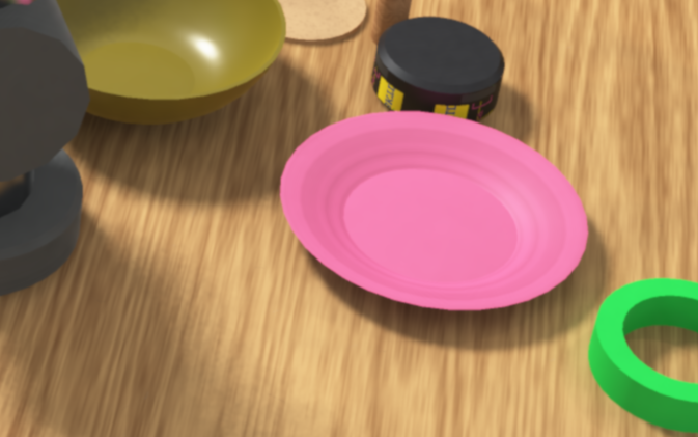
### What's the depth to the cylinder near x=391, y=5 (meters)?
1.6 metres

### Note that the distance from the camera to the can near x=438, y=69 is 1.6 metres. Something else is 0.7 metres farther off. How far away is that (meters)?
2.3 metres

